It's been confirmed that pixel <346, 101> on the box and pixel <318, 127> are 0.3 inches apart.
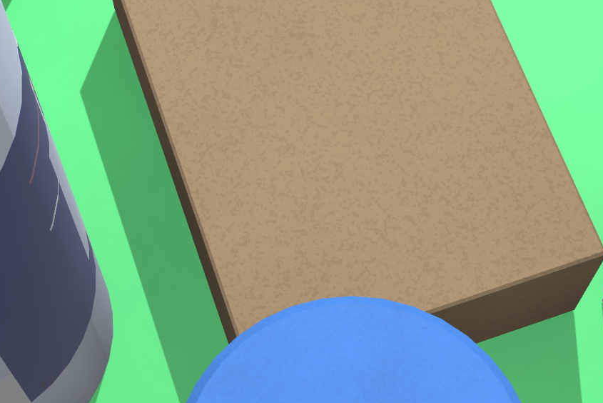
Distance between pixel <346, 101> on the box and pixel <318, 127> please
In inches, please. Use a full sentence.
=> The segment joining pixel <346, 101> on the box and pixel <318, 127> has a length of 0.3 inches.
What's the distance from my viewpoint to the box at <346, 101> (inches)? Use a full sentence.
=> The depth of the box at <346, 101> is 11 inches.
